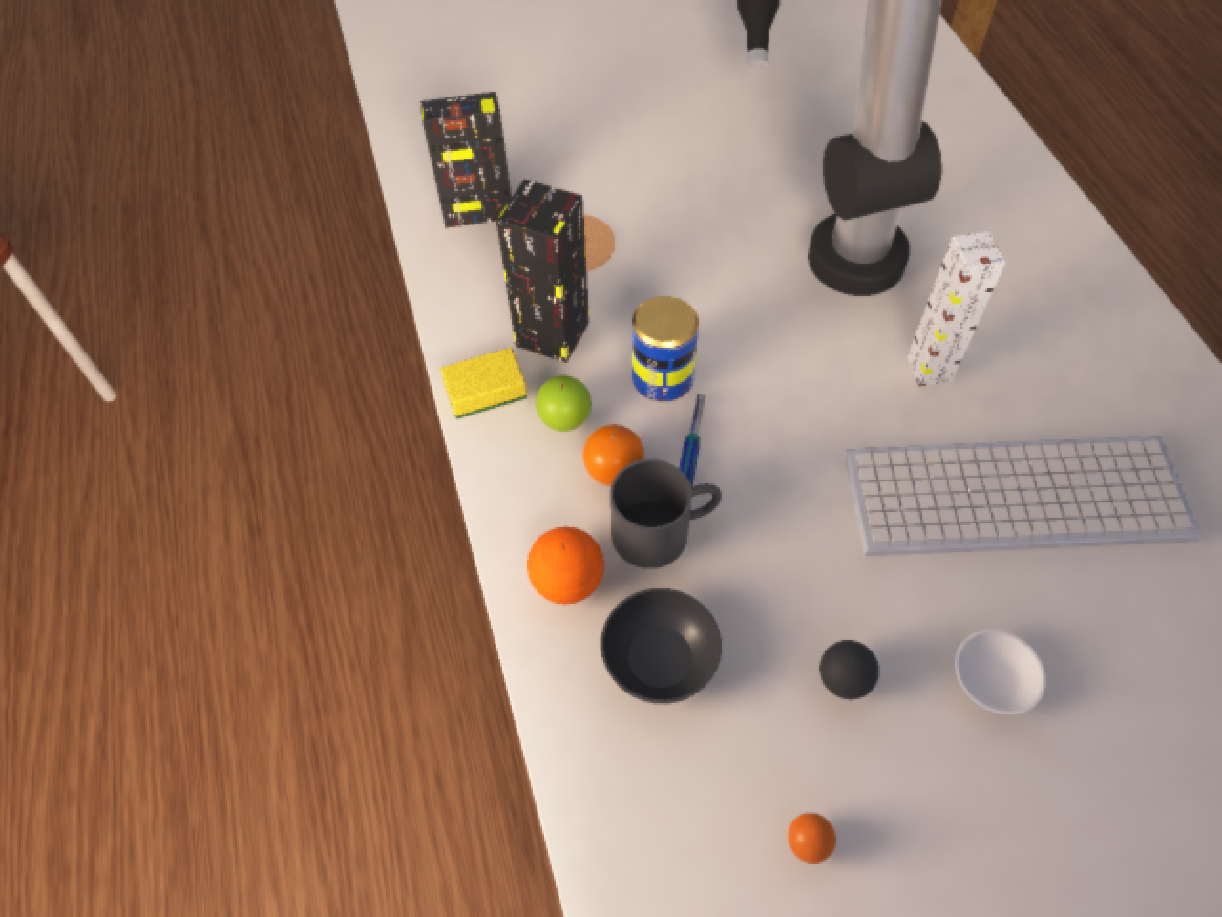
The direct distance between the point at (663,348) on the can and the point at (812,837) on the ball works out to 51 cm.
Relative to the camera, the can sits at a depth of 108 cm.
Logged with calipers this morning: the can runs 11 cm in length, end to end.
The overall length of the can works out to 11 cm.
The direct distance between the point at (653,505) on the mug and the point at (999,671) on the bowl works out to 36 cm.
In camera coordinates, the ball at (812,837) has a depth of 79 cm.
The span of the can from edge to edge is 6 cm.
